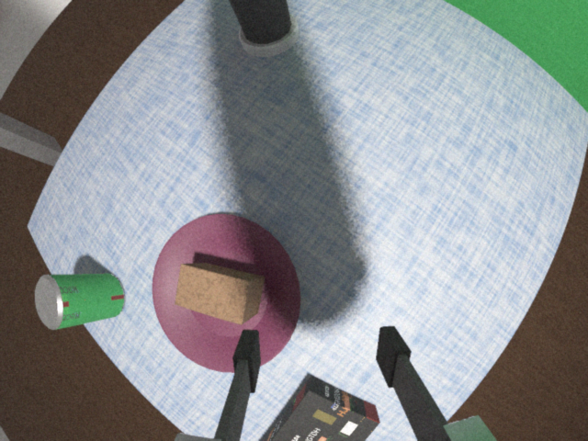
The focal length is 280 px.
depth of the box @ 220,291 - 254 mm
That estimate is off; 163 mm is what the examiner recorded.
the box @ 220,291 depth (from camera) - 163 mm
